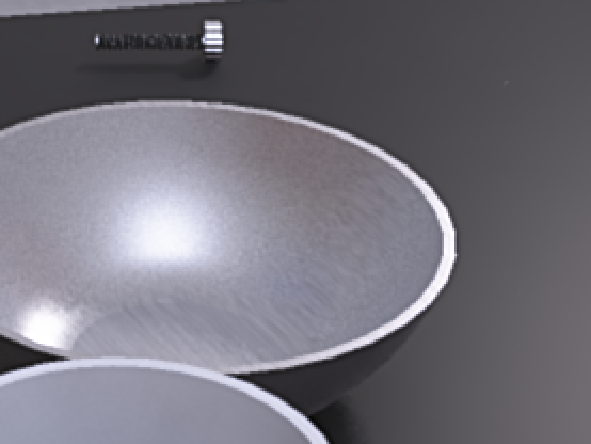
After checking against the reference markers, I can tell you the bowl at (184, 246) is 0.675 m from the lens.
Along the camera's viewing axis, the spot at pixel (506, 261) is 0.703 m out.
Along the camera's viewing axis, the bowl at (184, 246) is 0.675 m out.
